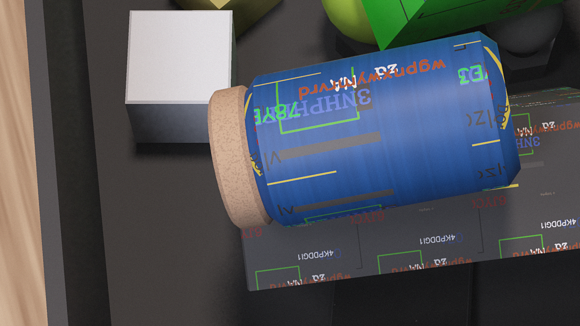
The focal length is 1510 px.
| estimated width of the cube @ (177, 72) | 6 centimeters. |
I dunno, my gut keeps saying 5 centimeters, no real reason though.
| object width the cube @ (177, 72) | 6 centimeters. |
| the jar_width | 6 centimeters. |
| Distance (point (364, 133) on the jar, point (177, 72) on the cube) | 18 centimeters. |
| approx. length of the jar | 12 centimeters. |
